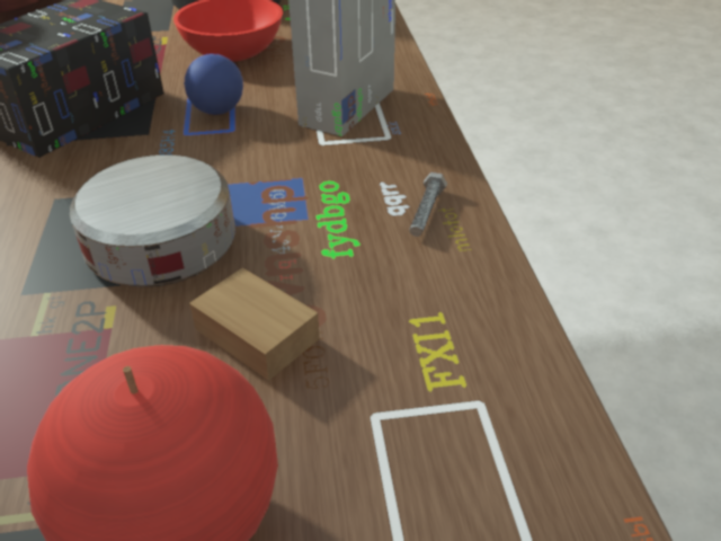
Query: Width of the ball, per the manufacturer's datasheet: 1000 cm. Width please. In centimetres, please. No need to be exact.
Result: It looks closer to 4 cm, so I'd double-check that 1000 cm.
